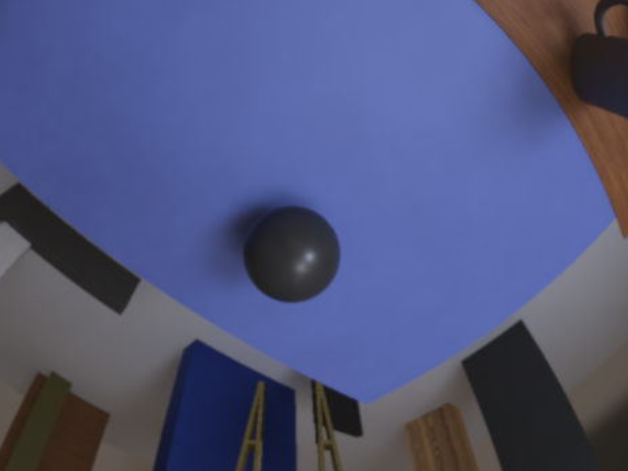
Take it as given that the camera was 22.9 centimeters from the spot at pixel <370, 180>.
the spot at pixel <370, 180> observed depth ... 22.9 centimeters
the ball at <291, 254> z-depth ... 18.4 centimeters
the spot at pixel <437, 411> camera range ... 231.1 centimeters
